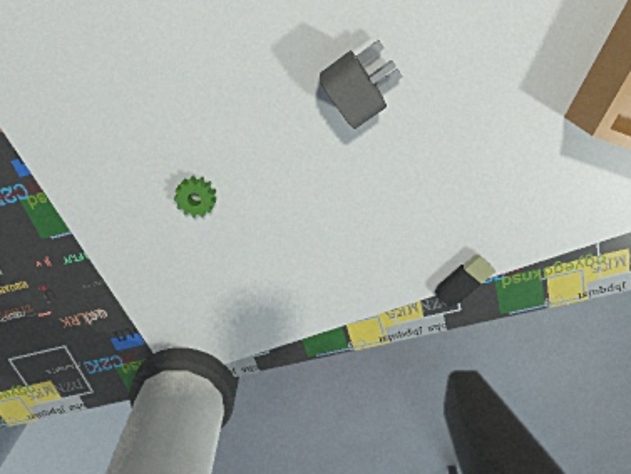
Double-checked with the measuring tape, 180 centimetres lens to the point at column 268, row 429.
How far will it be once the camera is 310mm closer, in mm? 1490
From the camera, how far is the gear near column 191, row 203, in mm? 397
